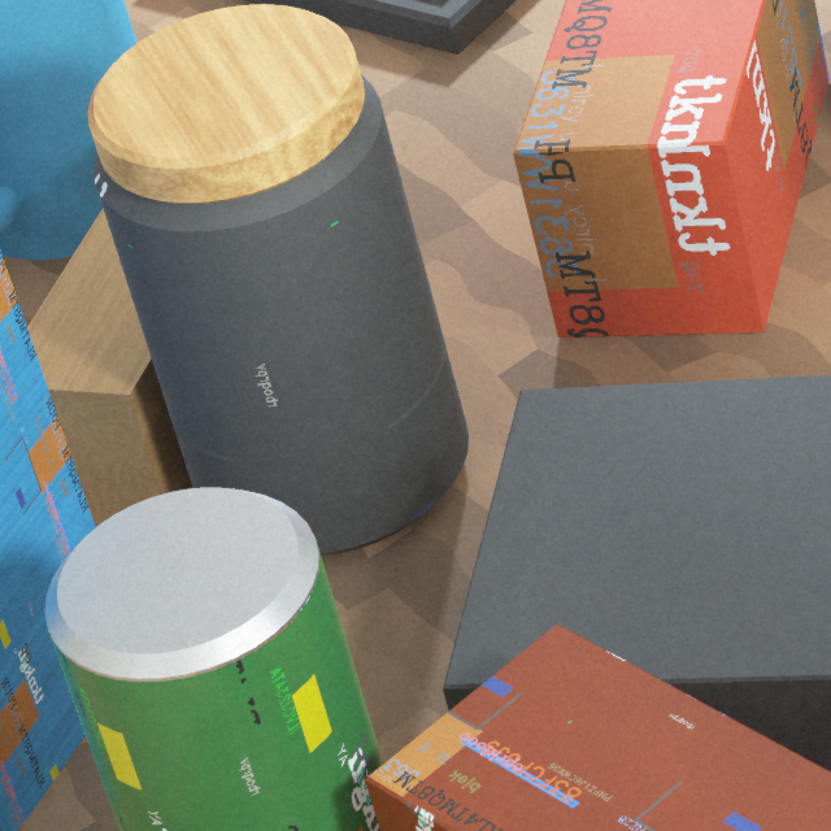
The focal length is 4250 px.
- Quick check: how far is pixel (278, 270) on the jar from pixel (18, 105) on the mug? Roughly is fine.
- 20 cm
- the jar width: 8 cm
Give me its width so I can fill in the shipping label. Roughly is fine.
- 8 cm
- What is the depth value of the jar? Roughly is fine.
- 115 cm
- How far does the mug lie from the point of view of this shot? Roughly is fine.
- 133 cm
